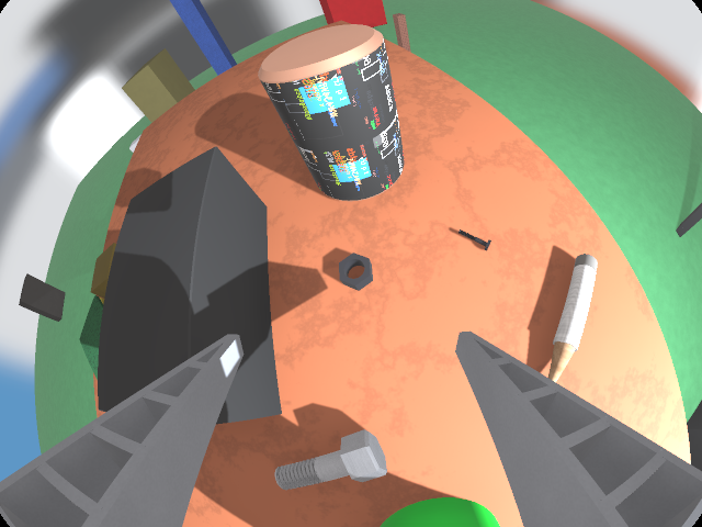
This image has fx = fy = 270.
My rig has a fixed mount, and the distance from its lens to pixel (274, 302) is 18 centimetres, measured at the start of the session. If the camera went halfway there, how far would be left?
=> 9 centimetres
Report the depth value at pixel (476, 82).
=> Approximately 131.1 centimetres
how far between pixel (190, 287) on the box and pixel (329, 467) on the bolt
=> Approximately 11.3 centimetres
